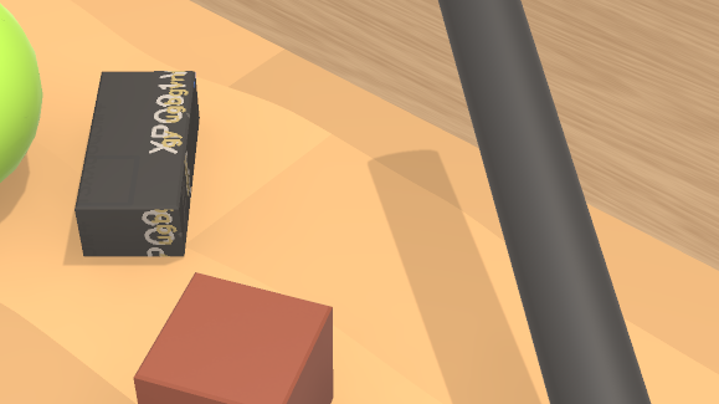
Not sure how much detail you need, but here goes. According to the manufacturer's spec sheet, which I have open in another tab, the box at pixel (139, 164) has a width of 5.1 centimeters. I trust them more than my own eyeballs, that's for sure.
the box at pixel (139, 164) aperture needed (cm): 5.1
